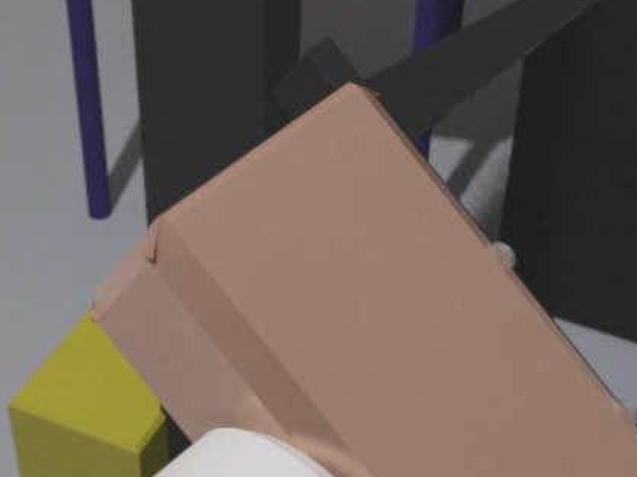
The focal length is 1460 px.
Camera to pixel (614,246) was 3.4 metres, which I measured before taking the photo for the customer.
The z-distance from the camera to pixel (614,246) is 3.4 metres.
